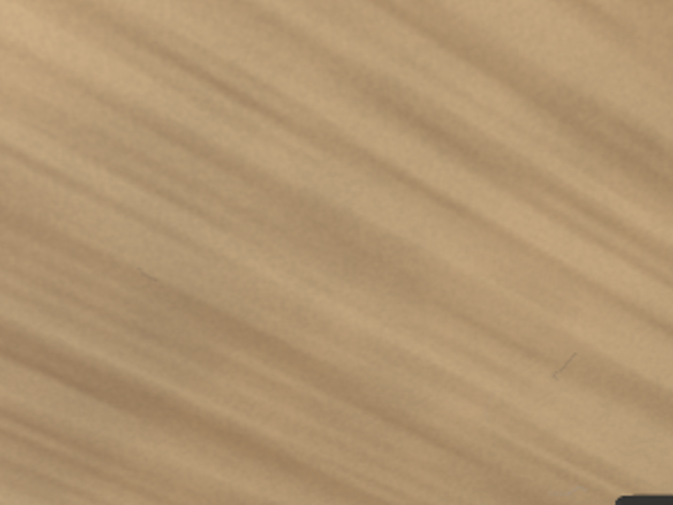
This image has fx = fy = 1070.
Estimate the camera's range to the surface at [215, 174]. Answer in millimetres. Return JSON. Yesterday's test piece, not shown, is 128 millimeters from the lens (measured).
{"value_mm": 129}

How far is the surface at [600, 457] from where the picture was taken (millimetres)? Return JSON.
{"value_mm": 156}

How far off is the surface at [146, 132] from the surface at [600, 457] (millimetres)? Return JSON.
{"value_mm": 80}

